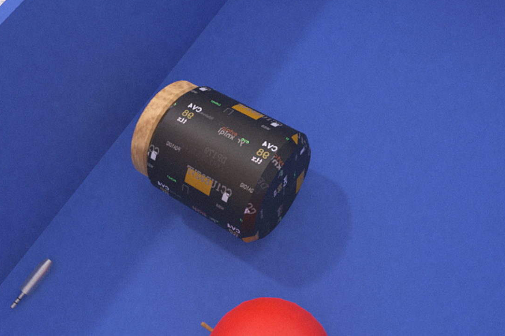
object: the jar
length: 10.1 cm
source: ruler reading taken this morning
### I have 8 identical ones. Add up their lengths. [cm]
80.8 cm.

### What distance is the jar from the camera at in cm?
28.1 cm.

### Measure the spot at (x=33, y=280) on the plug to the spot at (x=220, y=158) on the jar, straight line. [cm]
14.7 cm.

